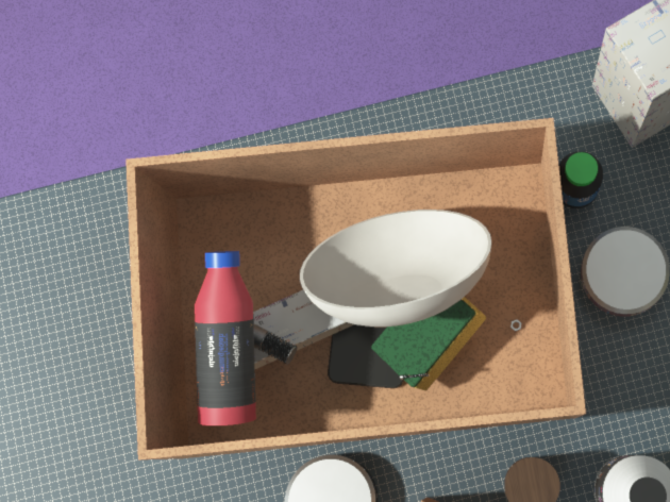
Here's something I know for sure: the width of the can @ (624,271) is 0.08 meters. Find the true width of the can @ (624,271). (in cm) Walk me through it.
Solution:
Actual size = 8.0 cm, as given
Answer: 8.0 cm
